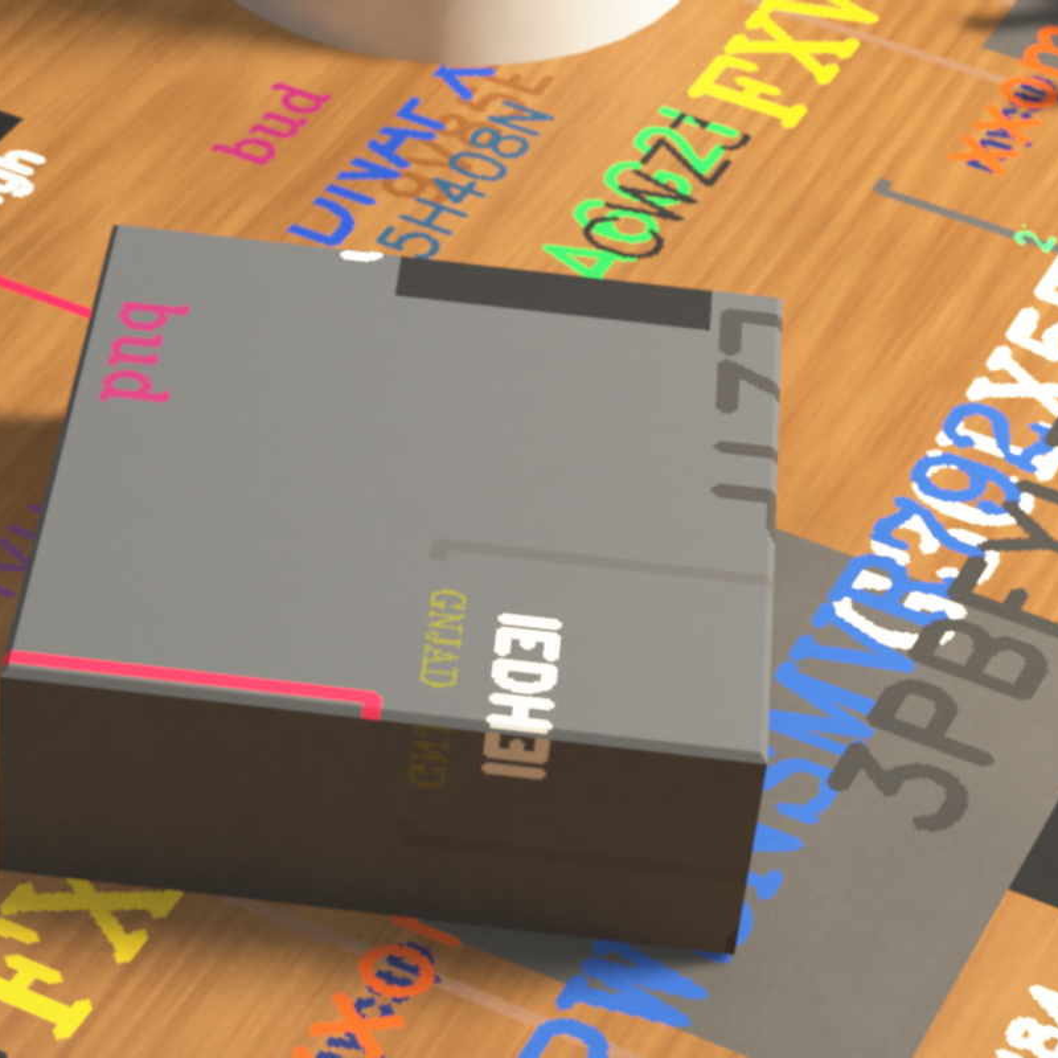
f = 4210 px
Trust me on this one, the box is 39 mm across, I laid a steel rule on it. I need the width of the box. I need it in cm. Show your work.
Actual span ≈ 3.9 cm (from the question)
Answer: 3.9 cm
